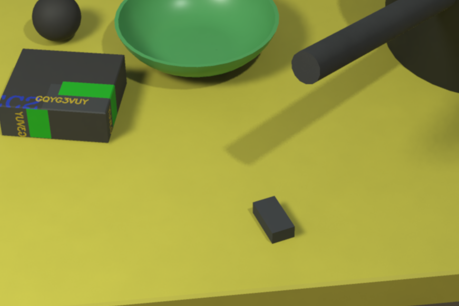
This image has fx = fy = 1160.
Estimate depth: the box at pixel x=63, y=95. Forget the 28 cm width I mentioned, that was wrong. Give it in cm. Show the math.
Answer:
Actual size ≈ 8.8 cm
Endpoints: (4, 90), (122, 99)
Size in pixels = √((122 − 4)² + (99 − 90)²) = 118 px
Depth = focal length × actual size ÷ size in pixels = 1160 × 8.8 ÷ 118 = 86.5 cm
